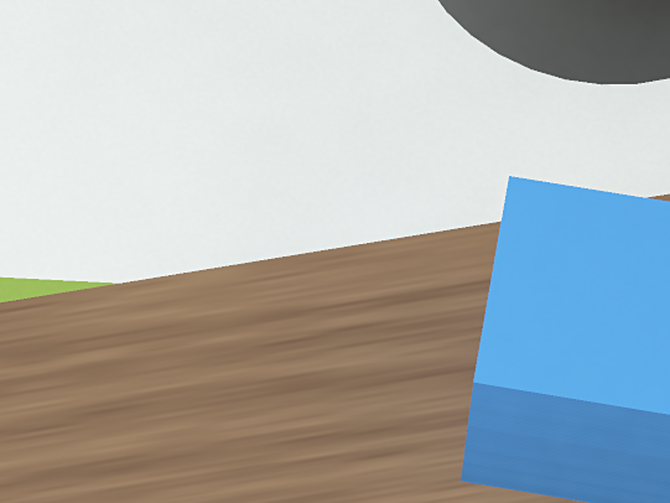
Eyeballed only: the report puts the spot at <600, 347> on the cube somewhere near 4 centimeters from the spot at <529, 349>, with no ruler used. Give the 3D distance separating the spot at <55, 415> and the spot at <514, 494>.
About 6.8 centimeters.
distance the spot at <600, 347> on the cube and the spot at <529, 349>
About 1 centimeter.
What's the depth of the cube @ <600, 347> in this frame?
About 55.4 centimeters.
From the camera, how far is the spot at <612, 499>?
About 57.7 centimeters.
